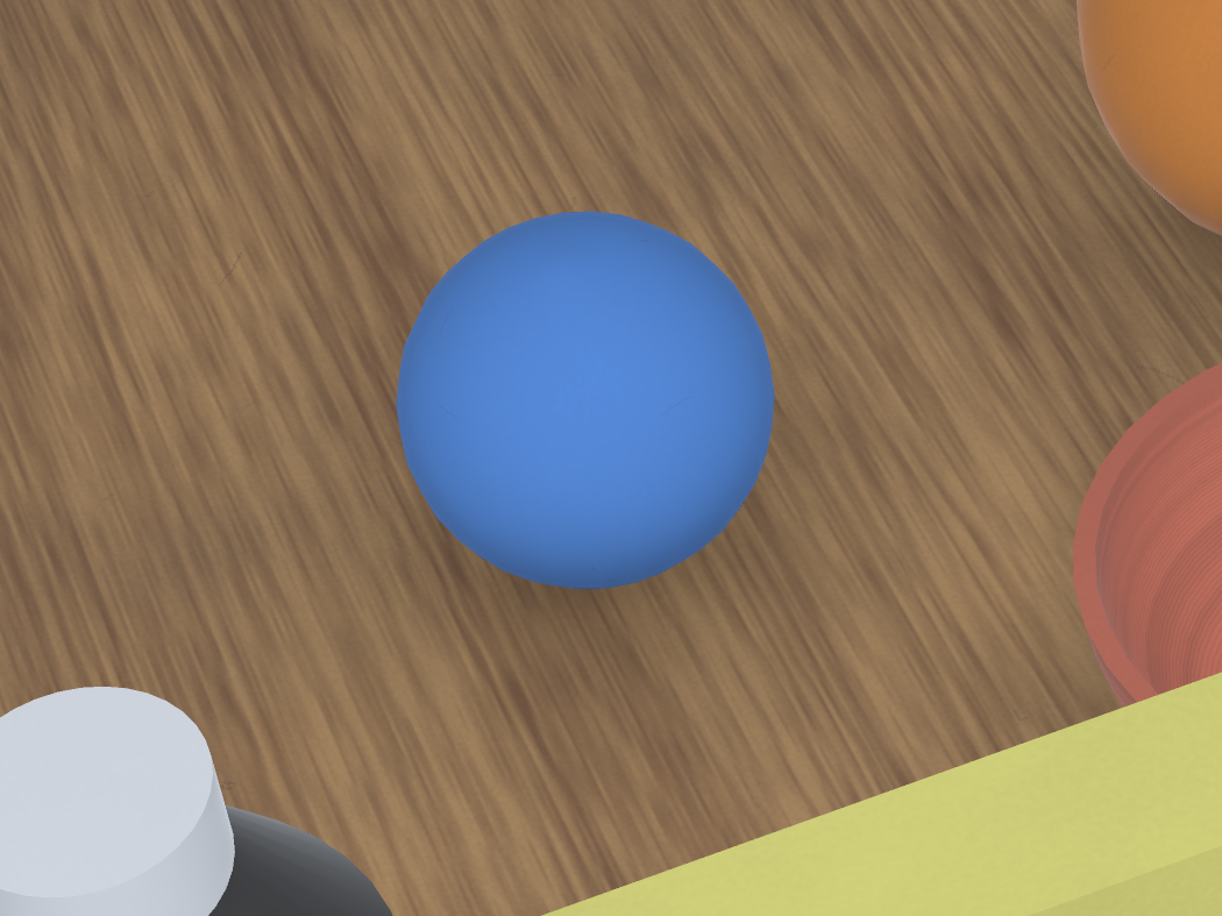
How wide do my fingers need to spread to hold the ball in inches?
2.1 inches
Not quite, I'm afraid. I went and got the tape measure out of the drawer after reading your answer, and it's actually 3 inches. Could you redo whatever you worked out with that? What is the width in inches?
3 inches
